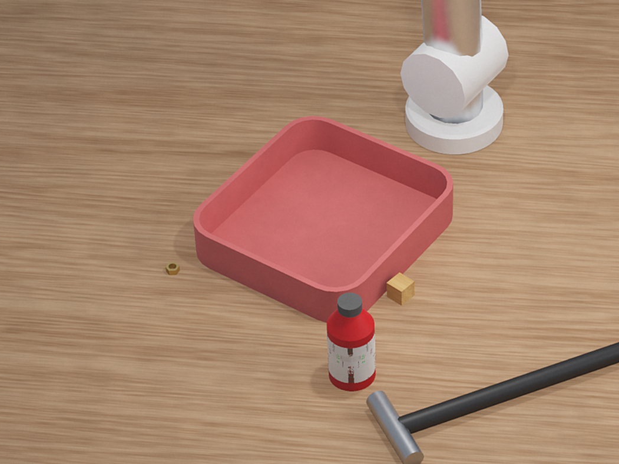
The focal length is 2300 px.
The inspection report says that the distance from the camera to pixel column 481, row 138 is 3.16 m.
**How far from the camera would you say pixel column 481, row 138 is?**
3.16 m

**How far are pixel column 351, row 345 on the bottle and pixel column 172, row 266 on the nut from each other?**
Around 0.34 m

